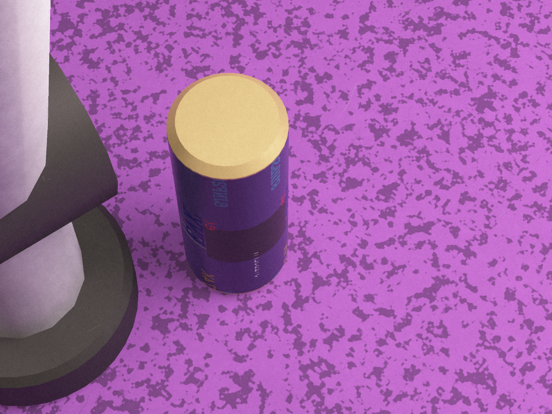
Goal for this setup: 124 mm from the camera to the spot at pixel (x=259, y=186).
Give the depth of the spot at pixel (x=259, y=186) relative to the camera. 580 mm
